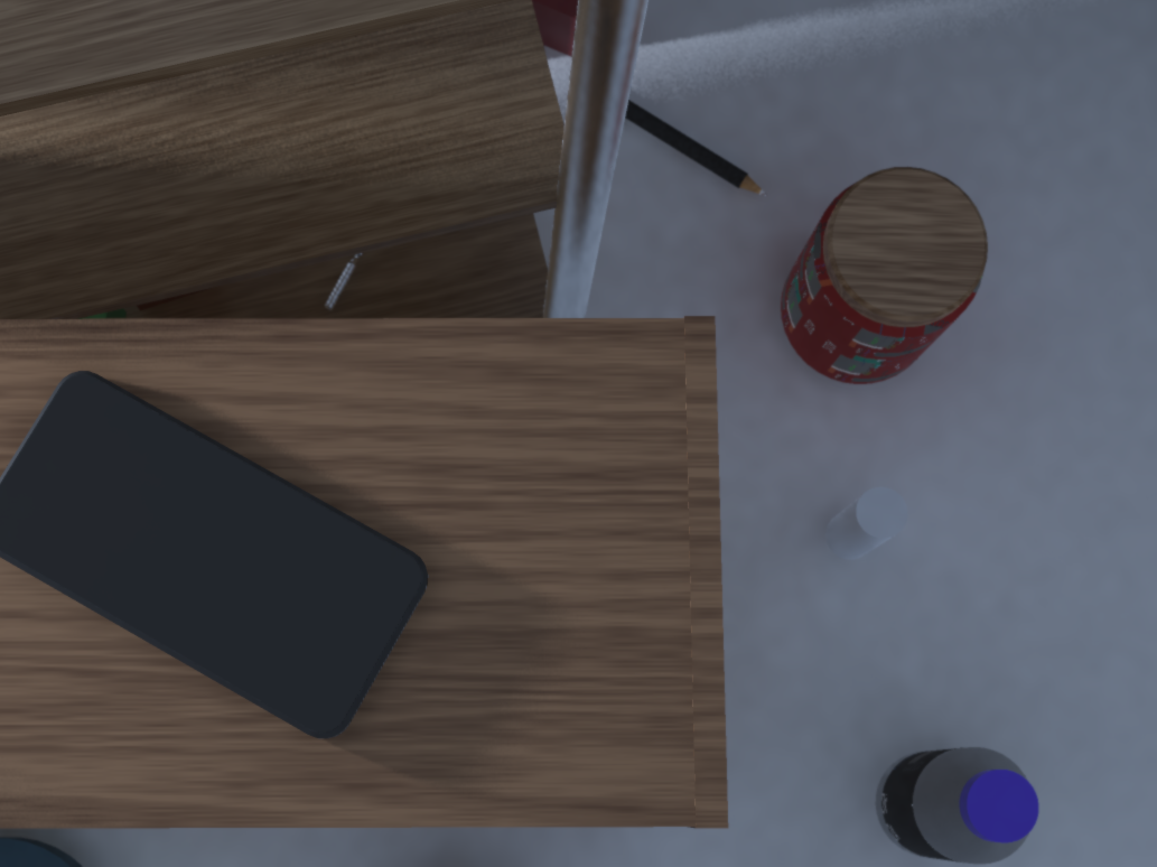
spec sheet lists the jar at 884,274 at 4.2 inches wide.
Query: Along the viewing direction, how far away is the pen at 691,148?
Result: 53.7 inches.
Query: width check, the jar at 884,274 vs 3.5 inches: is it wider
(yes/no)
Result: Yes.
